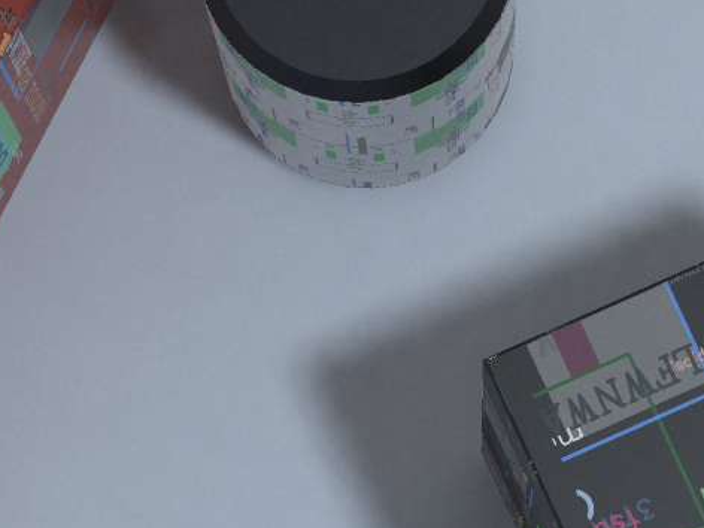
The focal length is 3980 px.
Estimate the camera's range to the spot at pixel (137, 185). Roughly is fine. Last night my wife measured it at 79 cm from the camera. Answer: No need to estimate: it's 79 cm.
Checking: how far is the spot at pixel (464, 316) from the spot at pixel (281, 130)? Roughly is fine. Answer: It comes to 6 cm.
